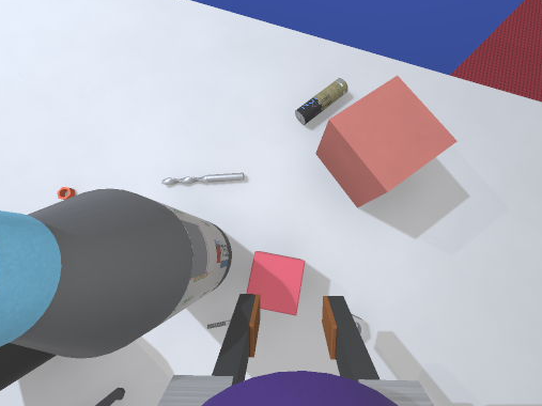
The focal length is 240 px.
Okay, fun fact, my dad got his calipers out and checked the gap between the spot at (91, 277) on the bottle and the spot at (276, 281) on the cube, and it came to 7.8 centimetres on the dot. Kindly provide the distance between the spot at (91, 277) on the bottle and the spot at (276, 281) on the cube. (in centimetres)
7.8
